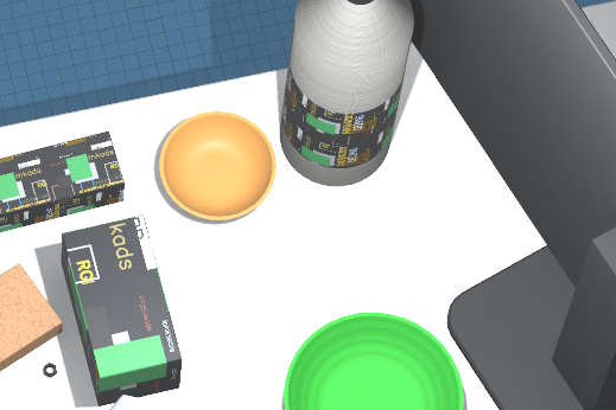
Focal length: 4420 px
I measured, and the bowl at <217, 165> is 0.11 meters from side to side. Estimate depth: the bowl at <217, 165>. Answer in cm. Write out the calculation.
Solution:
Real size = 11.0 cm (your figure)
Opposite edges: (159, 165), (275, 165)
Size in pixels = 275 - 159 = 116 px
Depth = focal length * real size / size in pixels = 4420 * 11.0 / 116 = 419.1 cm
